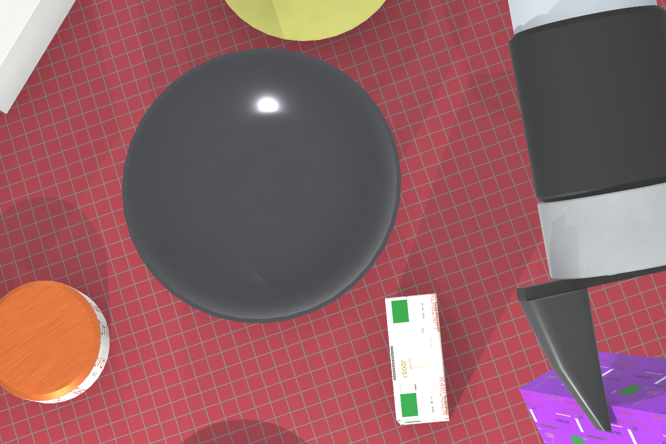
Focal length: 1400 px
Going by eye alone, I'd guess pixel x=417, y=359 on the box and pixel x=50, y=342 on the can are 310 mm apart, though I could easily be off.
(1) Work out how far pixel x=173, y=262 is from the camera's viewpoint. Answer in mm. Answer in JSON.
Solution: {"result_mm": 987}
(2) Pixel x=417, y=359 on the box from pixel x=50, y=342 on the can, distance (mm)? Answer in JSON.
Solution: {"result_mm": 261}
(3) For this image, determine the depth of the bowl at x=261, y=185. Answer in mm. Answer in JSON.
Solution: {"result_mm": 1023}
